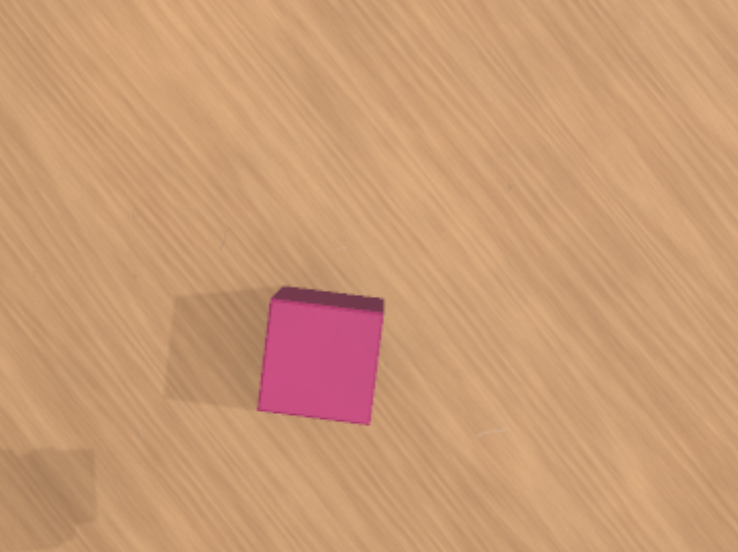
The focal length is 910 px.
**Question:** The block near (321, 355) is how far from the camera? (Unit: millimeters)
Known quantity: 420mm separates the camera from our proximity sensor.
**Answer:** 244

